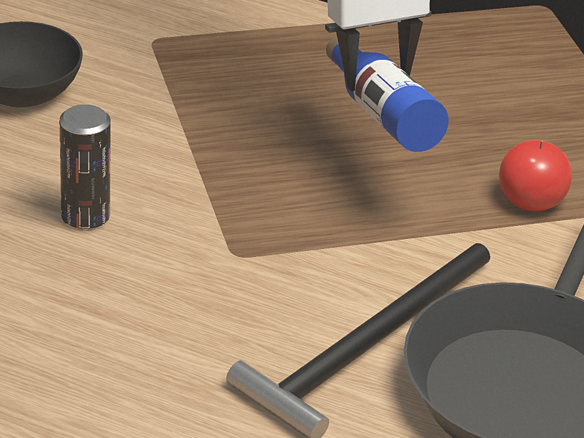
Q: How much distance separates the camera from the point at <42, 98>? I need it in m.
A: 2.01
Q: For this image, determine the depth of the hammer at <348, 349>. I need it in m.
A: 1.71
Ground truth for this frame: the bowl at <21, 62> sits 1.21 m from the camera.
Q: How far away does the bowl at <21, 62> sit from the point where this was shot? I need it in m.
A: 1.21
